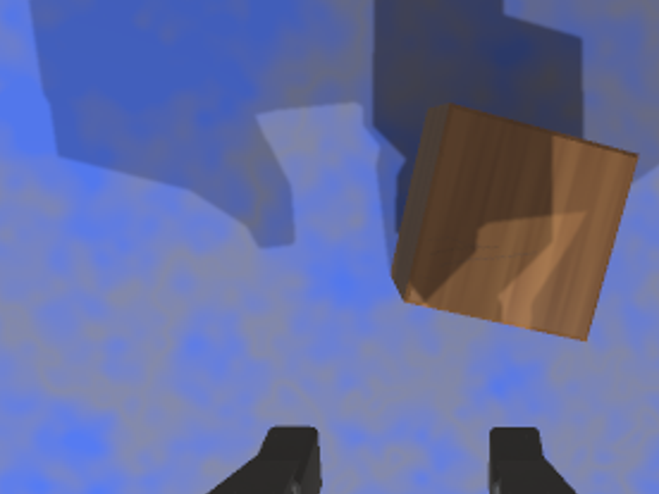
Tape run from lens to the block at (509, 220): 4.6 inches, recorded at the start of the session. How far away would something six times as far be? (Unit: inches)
It works out to 27.6 inches.
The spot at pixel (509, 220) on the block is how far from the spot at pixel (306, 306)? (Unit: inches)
Straight line: 1.7 inches.
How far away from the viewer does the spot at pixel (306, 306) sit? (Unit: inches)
5.7 inches.
